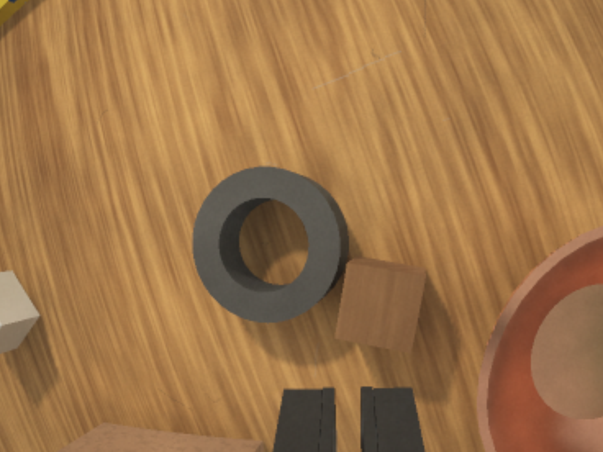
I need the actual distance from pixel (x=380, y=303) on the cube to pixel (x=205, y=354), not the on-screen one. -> 8.2 cm
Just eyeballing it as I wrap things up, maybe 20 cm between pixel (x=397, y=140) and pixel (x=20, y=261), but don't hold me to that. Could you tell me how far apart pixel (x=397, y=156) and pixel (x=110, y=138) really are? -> 12.3 cm
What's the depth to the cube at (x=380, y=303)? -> 14.3 cm
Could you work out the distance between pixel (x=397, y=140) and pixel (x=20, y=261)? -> 18.9 cm
